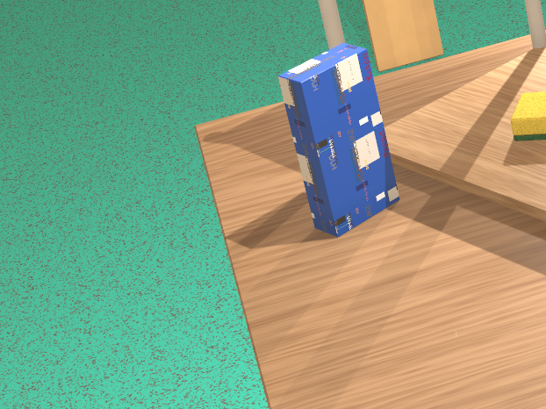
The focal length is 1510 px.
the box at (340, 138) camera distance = 1.51 m.
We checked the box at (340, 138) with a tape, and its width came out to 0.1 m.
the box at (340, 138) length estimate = 0.19 m.
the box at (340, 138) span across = 0.1 m.
